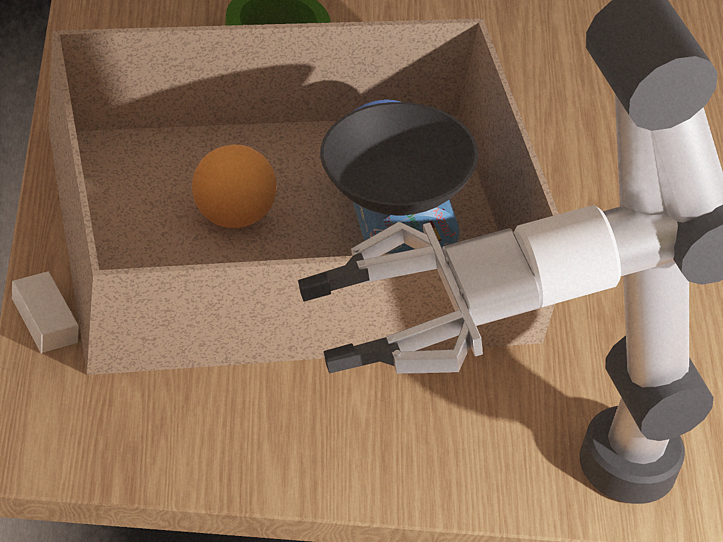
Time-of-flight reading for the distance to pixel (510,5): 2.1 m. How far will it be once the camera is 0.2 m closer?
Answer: 1.9 m
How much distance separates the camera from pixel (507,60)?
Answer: 2.04 m
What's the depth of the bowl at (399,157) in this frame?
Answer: 1.78 m
